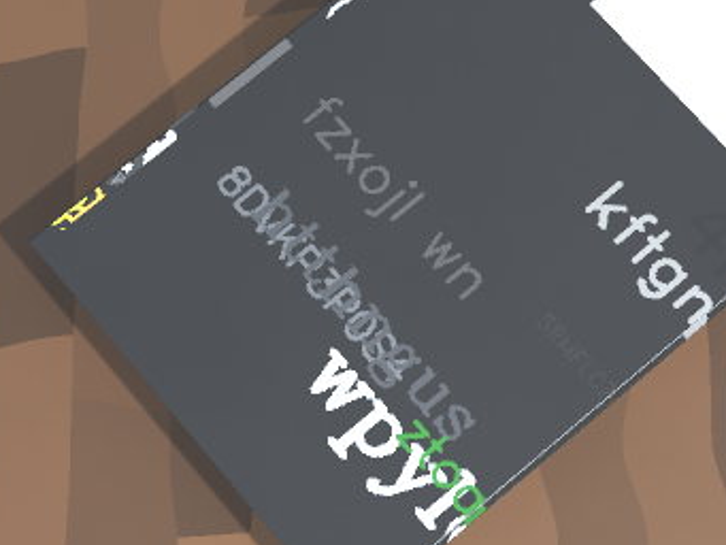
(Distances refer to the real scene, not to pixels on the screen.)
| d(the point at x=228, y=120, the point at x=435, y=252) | 6 centimeters. |
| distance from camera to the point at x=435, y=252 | 46.8 centimeters. |
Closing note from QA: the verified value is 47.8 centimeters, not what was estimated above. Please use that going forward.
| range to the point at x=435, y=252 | 47.8 centimeters. |
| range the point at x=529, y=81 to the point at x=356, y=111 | 4.3 centimeters. |
